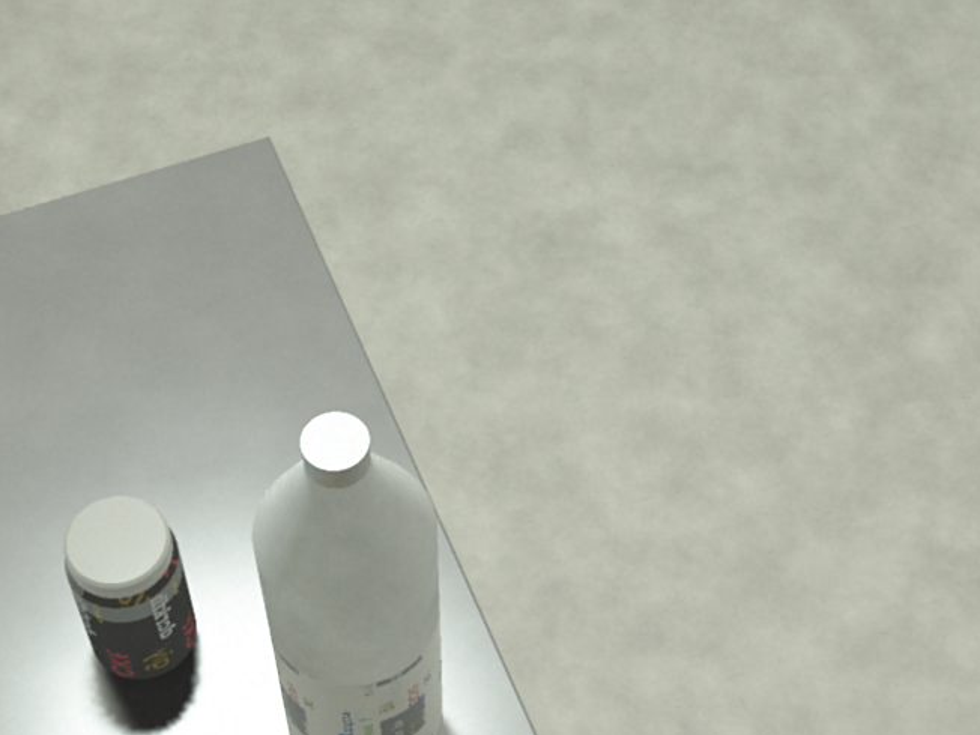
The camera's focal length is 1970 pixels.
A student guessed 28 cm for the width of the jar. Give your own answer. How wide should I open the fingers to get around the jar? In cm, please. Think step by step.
Depth: about 107.6 cm
Opposite edges: (77, 604), (182, 570)
Span in the image = sqrt((182 - 77)^2 + (604 - 570)^2) = 110 px
True span = depth * span in the image / focal length = 107.6 * 110 / 1970 = 6.0 cm
